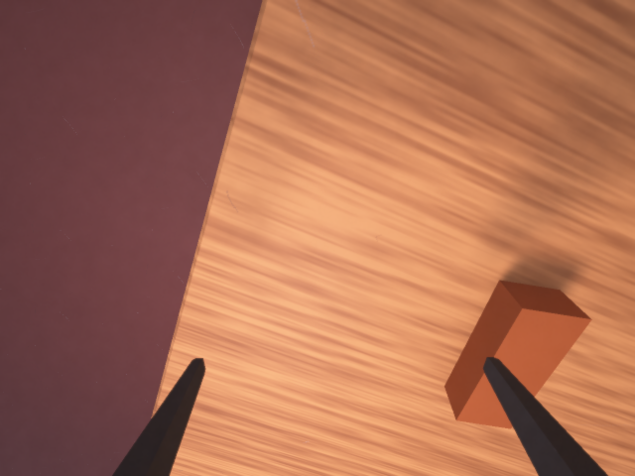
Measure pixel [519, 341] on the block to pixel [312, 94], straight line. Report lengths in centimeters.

12.7

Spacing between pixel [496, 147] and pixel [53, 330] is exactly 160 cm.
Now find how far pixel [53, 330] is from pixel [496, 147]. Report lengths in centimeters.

160

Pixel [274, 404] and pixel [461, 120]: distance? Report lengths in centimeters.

18.1

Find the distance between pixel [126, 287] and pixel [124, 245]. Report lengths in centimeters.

17.4

